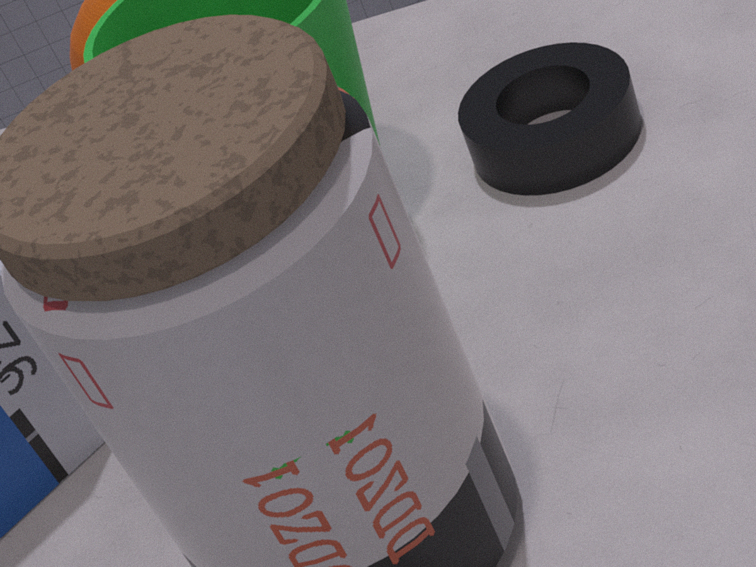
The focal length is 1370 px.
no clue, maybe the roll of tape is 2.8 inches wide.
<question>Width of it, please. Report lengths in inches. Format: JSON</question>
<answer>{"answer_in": 2.2}</answer>
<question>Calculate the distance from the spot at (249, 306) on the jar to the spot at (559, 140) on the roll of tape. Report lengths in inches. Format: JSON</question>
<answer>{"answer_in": 7.8}</answer>
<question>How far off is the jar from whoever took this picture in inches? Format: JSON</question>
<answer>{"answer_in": 10.2}</answer>
